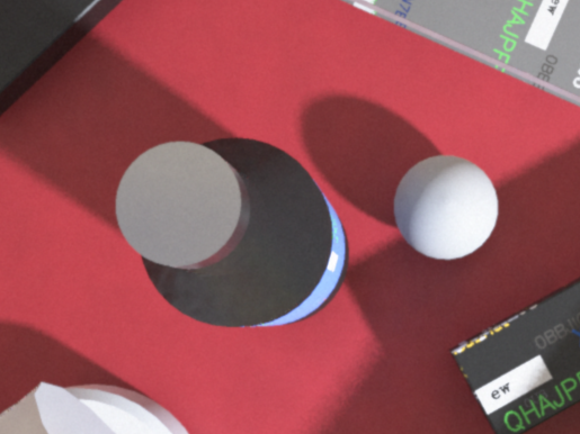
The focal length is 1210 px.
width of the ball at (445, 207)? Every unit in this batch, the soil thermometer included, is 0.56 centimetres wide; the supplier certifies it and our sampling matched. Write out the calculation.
Depth ≈ 48.9 cm
Edge pixels: (394, 206), (497, 206)
Size in pixels = 497 − 394 = 103 px
Physical size = depth × size in pixels ÷ focal length = 48.9 × 103 ÷ 1210 = 4.2 cm
